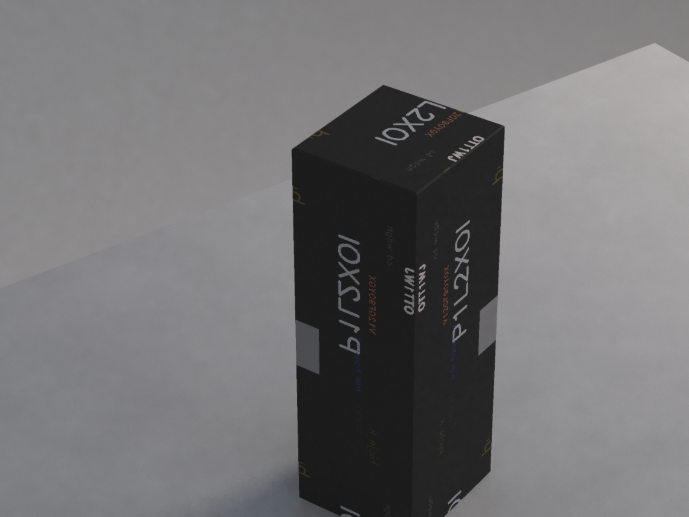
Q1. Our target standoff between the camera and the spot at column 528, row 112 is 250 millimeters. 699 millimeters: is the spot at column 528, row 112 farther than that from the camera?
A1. yes

